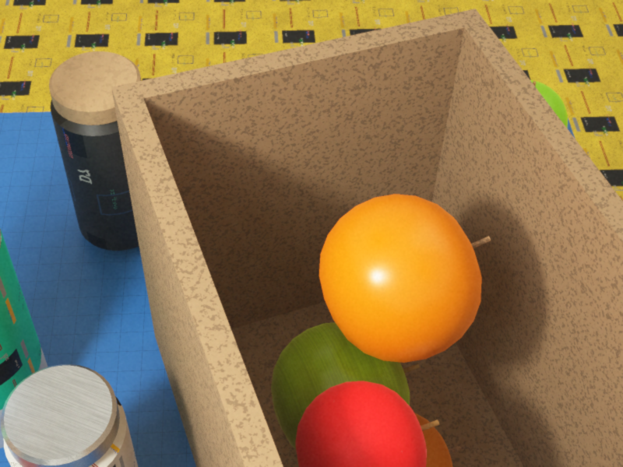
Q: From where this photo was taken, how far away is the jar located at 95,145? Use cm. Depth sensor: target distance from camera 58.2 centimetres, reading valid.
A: Based on your figure, 58.2 centimetres.
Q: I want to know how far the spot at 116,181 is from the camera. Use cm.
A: 60.9 centimetres.
